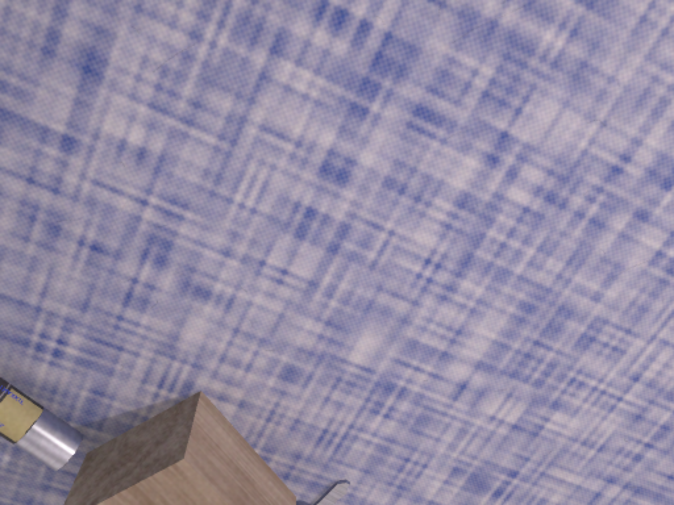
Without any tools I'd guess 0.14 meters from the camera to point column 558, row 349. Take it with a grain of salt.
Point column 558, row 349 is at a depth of 0.27 meters.
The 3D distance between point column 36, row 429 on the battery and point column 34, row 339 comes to 0.037 meters.
